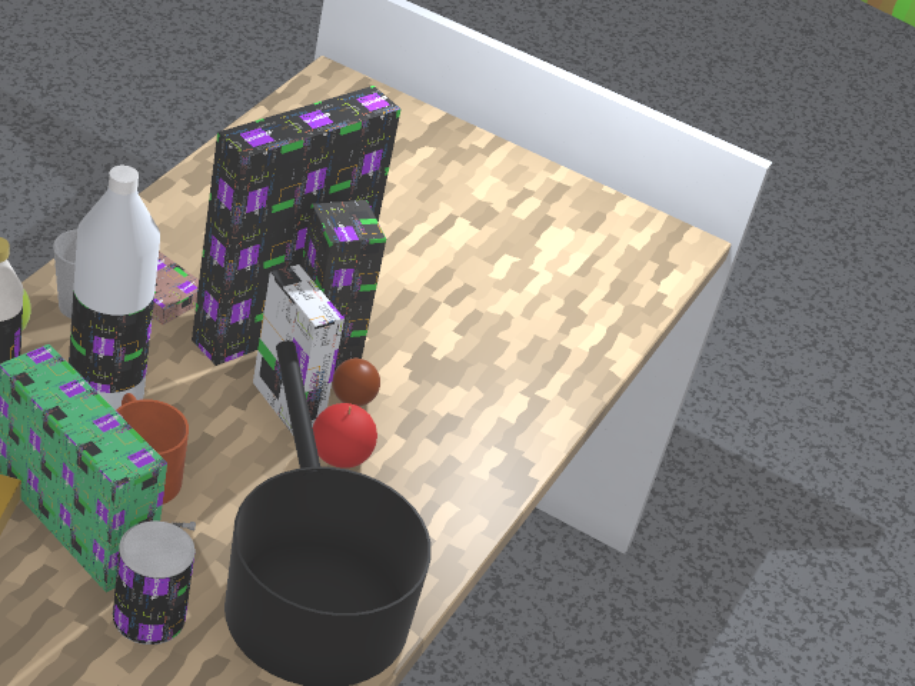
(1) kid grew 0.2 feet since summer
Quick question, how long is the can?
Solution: Probably 0.4 feet.
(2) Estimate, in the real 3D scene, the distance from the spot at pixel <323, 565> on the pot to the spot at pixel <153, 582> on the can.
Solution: Straight line: 0.8 feet.
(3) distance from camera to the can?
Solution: 5.8 feet, roughly.
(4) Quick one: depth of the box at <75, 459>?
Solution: 5.9 feet, roughly.
